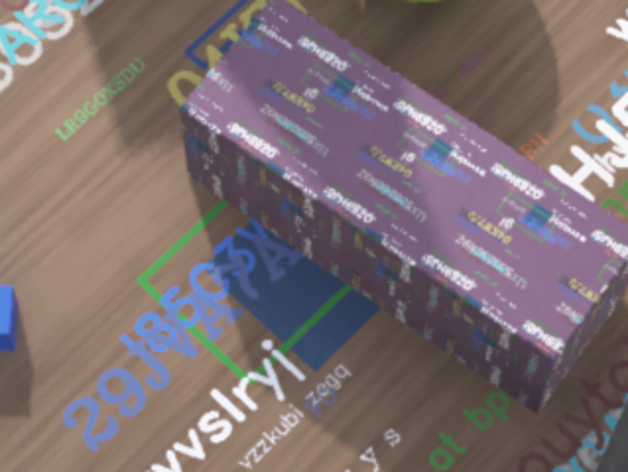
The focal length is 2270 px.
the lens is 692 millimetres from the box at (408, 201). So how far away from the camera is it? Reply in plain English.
Seen from the camera, the box at (408, 201) lies at a depth of 692 millimetres.

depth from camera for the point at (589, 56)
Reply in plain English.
The depth of the point at (589, 56) is 770 millimetres.

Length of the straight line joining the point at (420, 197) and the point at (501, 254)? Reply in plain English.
The 3D distance between the point at (420, 197) and the point at (501, 254) comes to 30 millimetres.

